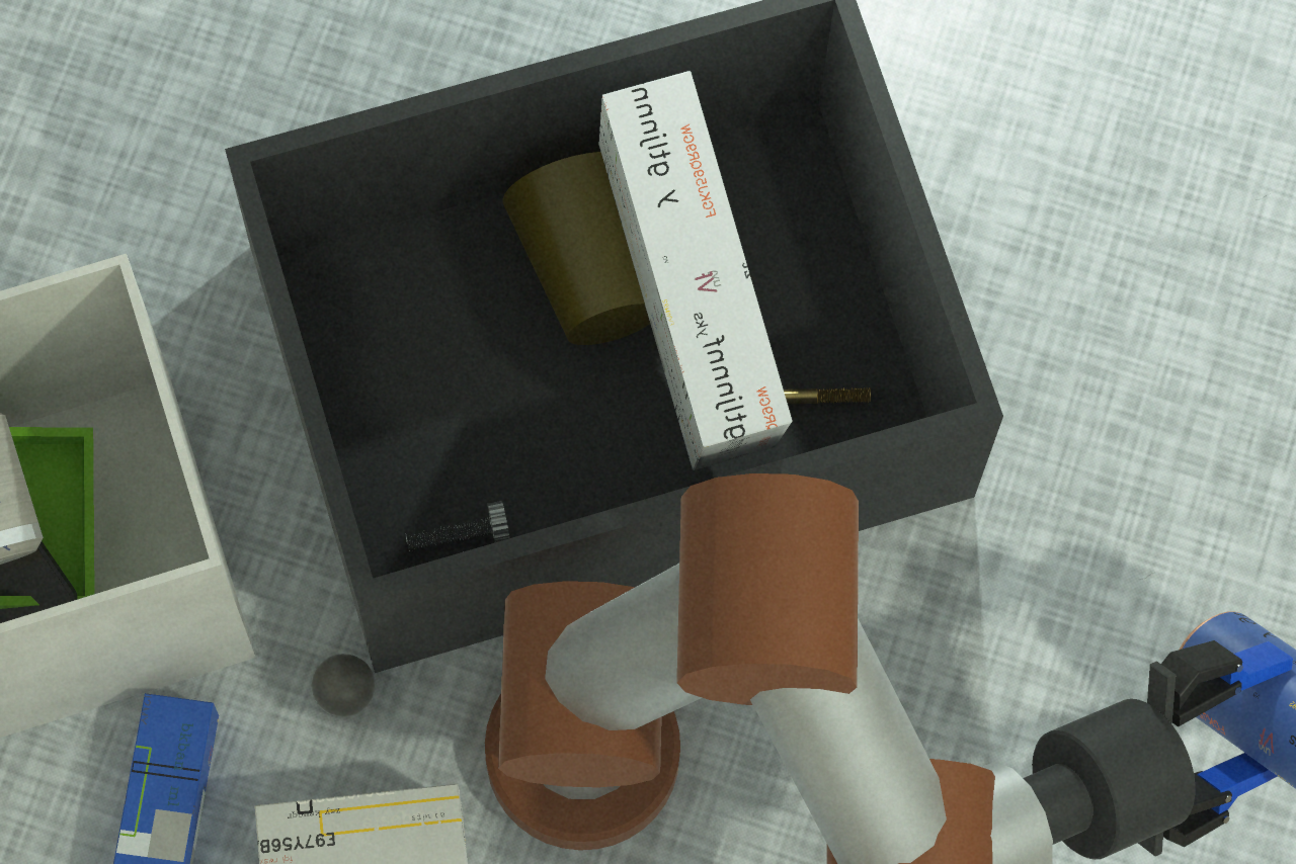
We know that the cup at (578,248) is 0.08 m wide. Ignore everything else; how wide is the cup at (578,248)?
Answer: 0.08 m
